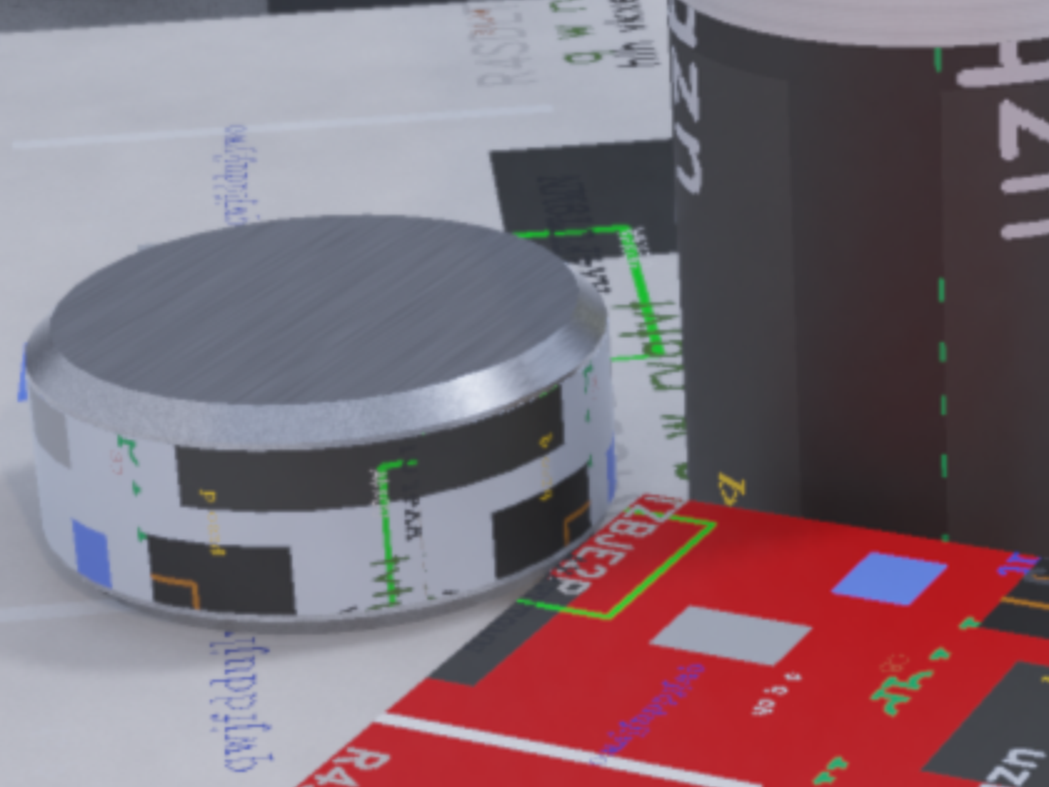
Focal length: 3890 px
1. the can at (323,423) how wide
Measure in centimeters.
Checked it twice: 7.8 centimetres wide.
7.8 centimetres
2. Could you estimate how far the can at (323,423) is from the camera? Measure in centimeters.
49.9 centimetres
